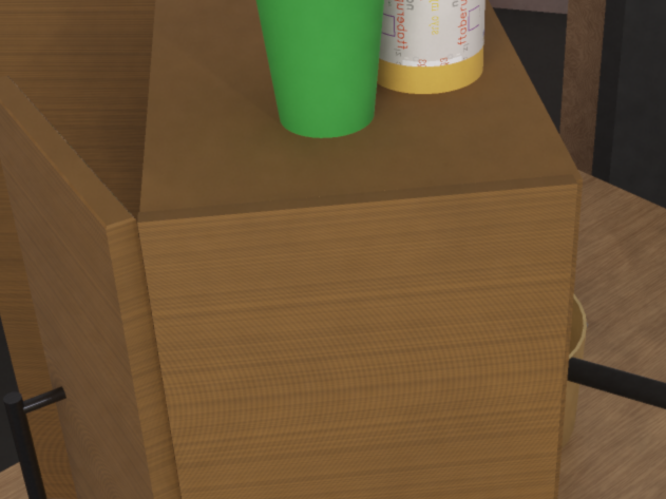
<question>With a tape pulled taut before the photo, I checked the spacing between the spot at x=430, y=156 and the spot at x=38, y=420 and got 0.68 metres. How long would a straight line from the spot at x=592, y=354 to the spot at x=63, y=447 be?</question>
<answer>0.589 metres</answer>
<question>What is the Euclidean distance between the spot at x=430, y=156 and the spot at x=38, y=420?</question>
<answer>0.68 metres</answer>
